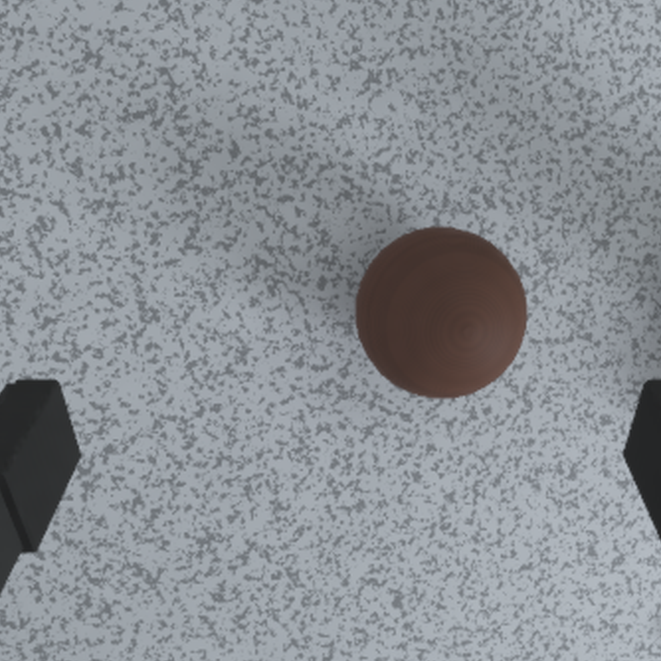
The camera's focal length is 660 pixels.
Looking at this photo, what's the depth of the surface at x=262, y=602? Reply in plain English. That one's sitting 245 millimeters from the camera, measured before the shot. The depth is 245 millimeters.
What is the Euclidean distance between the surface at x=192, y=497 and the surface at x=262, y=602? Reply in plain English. It comes to 47 millimeters.
